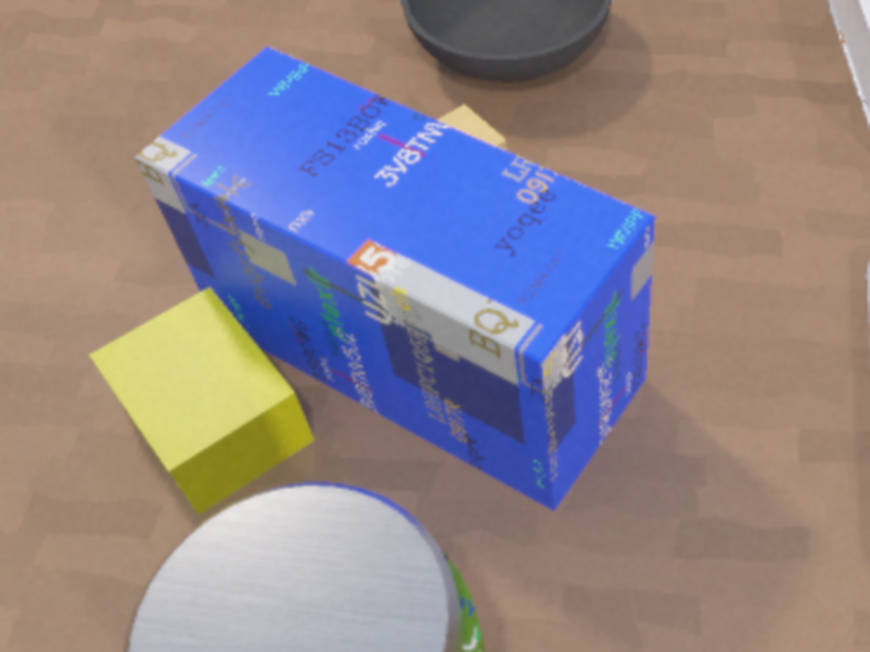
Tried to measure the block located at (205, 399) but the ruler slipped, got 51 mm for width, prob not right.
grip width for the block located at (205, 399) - 45 mm
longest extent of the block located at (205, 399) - 67 mm
